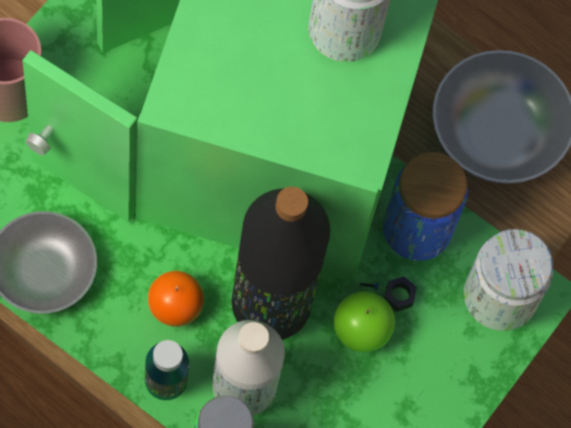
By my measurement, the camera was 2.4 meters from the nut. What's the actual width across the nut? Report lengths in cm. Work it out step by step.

Depth ≈ 240.0 cm (from the question)
Edge pixels: (385, 291), (414, 296)
Span in pixels = √((414 − 385)² + (296 − 291)²) = 29 px
Focal length ≈ 2210 px
True span = depth × span in pixels / focal length = 240.0 × 29 / 2210 = 3.1 cm
